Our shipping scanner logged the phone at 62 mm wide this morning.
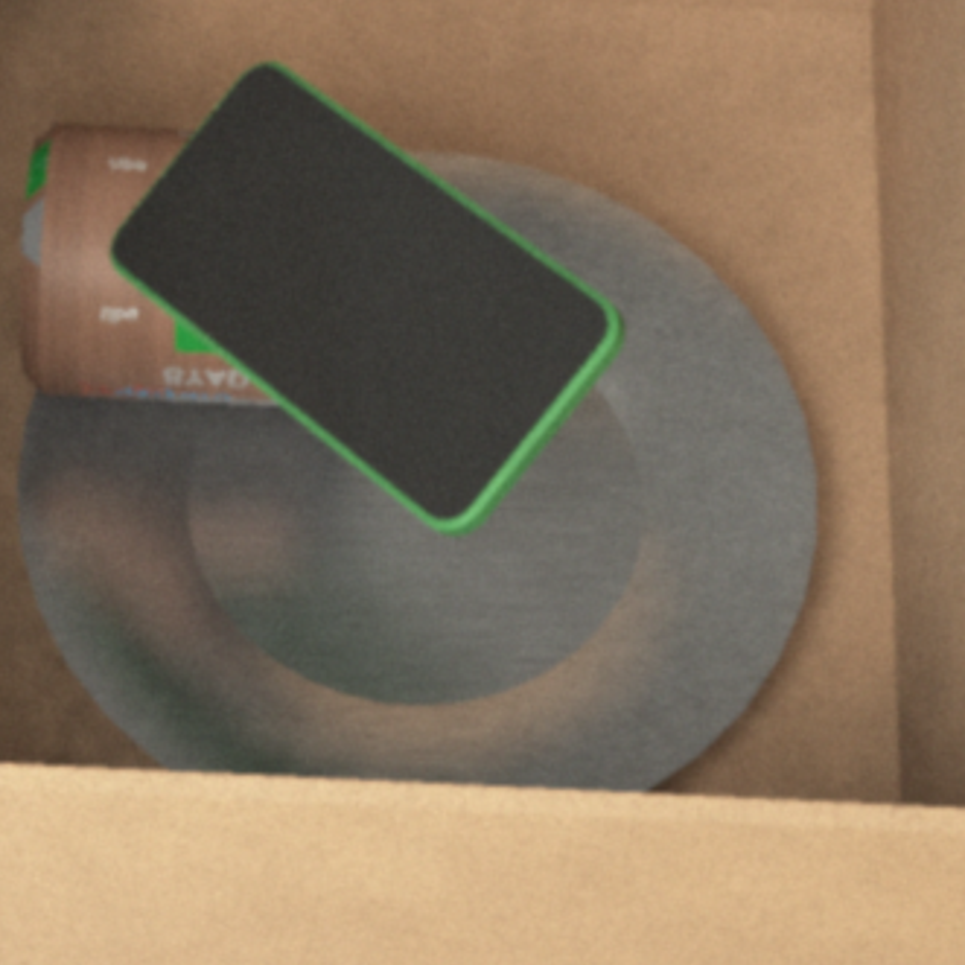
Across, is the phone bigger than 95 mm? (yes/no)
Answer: No.
